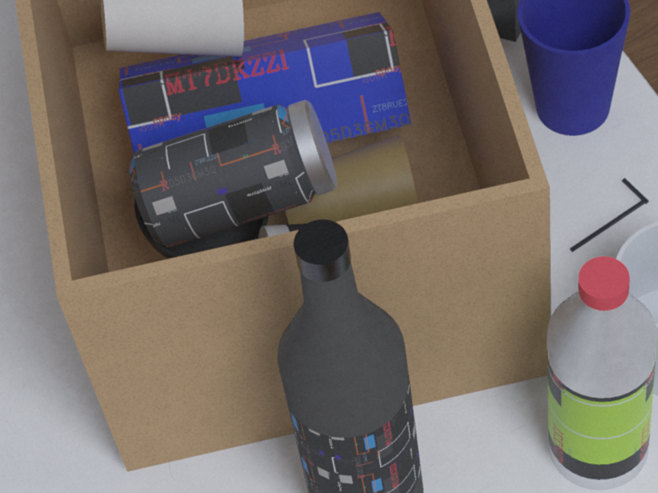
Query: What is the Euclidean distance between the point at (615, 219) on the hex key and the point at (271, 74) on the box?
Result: About 271 millimetres
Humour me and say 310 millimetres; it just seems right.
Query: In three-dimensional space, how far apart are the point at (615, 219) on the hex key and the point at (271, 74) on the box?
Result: About 271 millimetres
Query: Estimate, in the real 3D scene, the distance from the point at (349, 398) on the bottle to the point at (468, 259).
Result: About 136 millimetres
